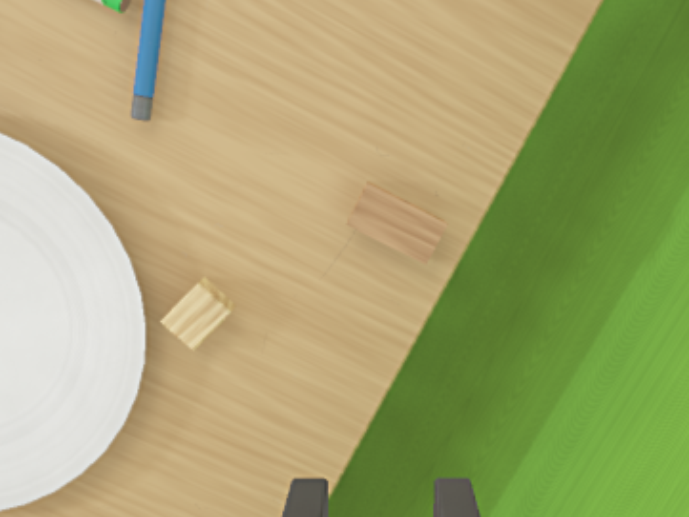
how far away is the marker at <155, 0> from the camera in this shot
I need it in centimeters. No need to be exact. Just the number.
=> 38
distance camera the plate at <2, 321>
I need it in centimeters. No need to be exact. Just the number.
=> 43
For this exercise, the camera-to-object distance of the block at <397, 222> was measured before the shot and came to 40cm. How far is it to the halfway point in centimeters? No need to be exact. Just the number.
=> 20
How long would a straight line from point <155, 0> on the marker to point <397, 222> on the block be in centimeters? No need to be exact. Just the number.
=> 19
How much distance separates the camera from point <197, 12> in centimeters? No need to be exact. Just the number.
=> 40
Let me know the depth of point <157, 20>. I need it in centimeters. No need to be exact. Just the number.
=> 39
